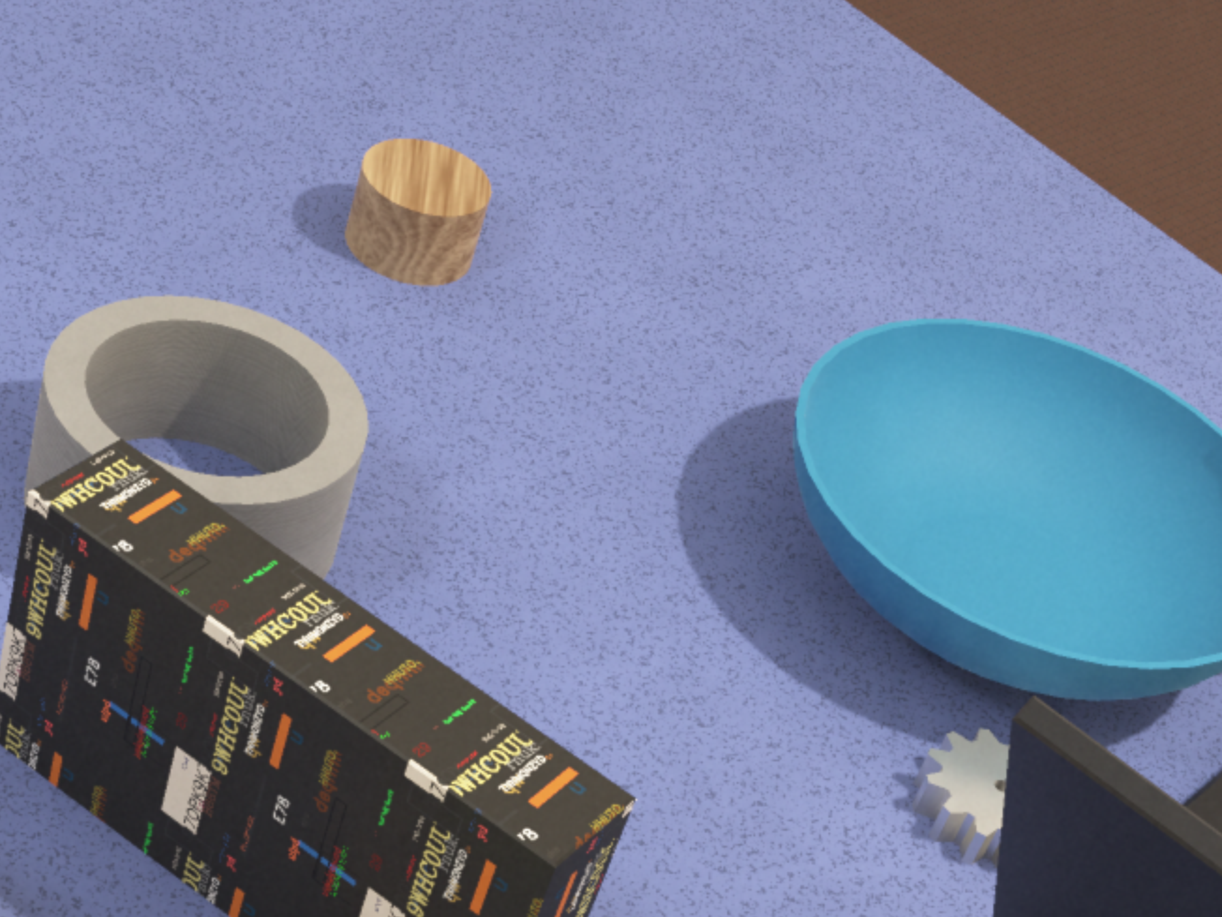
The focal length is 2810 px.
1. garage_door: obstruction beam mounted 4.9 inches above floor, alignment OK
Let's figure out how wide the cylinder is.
1.8 inches
